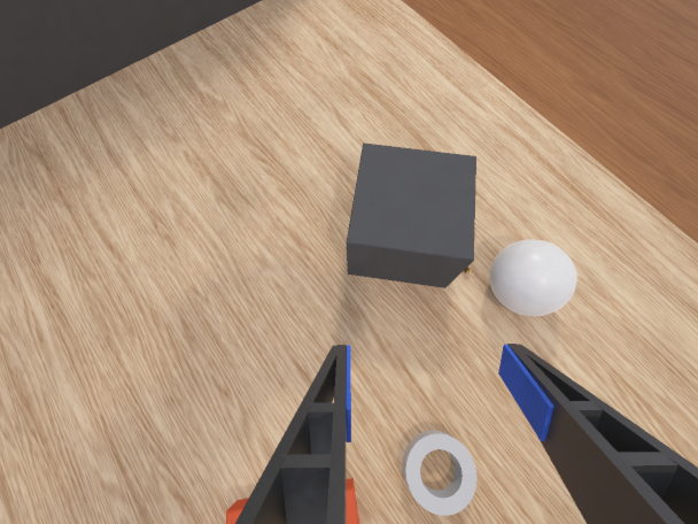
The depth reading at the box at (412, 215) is 258 millimetres.
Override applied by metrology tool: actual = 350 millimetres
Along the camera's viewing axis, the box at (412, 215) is 350 millimetres out.
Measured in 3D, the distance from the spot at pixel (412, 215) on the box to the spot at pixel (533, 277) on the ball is 144 millimetres.
